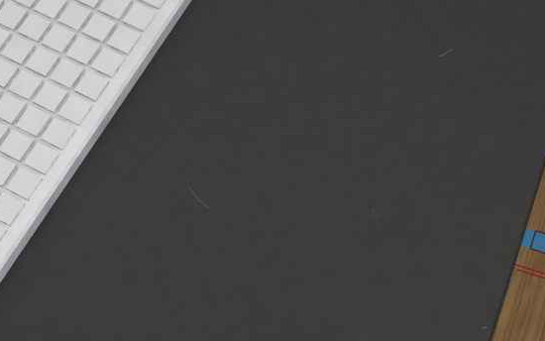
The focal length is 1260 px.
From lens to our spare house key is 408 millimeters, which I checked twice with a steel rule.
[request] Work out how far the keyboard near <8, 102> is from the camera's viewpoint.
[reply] around 777 millimeters
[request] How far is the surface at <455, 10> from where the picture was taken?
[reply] around 808 millimeters
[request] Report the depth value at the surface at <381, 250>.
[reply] around 741 millimeters
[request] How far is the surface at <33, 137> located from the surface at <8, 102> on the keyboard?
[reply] around 29 millimeters
